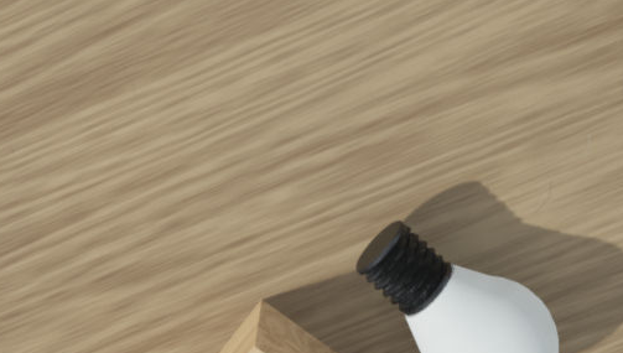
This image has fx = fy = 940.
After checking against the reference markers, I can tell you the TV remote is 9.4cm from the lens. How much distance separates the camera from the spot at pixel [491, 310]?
about 22cm
